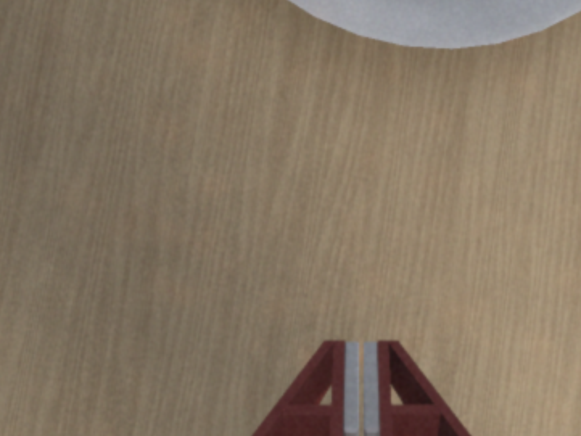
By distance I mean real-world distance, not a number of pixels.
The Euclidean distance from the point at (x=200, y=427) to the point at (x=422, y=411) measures 0.201 m.
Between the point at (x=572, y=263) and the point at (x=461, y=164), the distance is 0.065 m.
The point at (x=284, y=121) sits 0.305 m from the camera.
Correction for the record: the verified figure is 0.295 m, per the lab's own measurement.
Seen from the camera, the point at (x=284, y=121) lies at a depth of 0.295 m.
